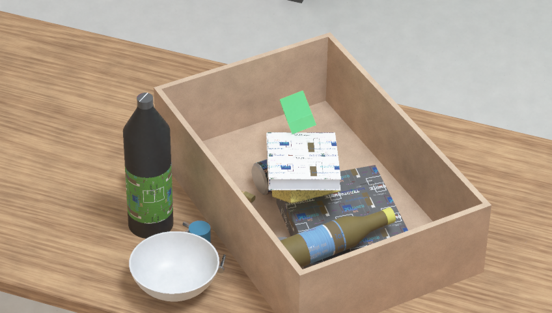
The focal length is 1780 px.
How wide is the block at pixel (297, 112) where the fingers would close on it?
0.05 m
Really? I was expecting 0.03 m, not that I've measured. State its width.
0.05 m
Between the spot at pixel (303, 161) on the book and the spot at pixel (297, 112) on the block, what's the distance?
0.14 m
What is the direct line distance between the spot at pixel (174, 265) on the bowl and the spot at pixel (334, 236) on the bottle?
0.32 m
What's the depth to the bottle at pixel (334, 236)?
3.28 m
